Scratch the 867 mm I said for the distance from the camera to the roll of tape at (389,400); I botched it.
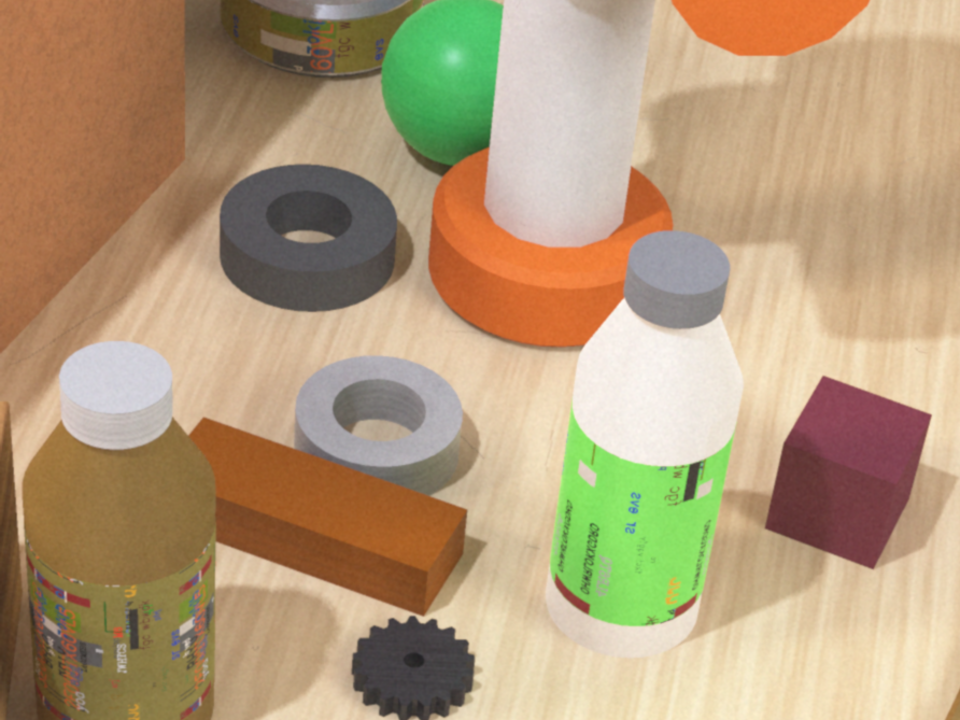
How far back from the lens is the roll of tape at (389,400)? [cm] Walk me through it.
Real size ≈ 5.9 cm
Endpoints: (301, 387), (459, 442)
Apparent size = √((459 - 301)² + (442 - 387)²) = 167 px
Focal length ≈ 2430 px
Depth = focal length · real size / apparent size = 2430 · 5.9 / 167 = 85.9 cm
